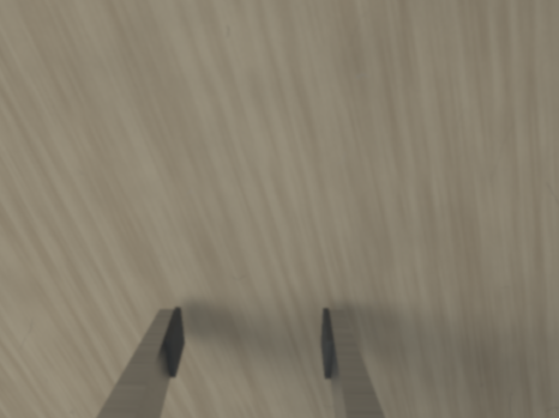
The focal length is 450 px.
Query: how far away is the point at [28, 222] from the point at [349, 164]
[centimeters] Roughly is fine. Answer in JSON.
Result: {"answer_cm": 11}
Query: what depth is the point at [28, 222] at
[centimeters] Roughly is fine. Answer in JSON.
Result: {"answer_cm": 15}
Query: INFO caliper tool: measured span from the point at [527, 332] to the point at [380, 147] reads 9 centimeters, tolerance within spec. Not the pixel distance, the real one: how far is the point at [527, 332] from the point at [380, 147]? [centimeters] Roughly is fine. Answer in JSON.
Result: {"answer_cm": 9}
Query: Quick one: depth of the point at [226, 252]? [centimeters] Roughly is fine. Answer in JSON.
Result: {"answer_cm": 15}
